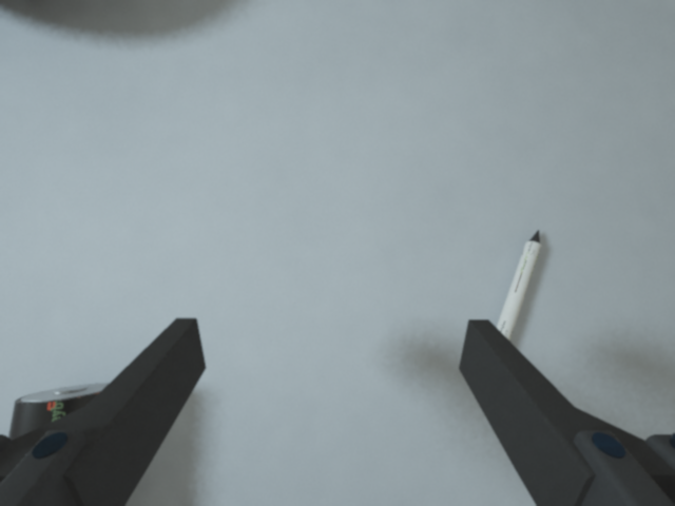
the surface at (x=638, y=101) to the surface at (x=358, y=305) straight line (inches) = 10
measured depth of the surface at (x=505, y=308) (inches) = 6.3
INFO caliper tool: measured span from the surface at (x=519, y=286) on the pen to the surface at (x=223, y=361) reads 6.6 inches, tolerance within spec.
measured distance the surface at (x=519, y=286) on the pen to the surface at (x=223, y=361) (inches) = 6.6
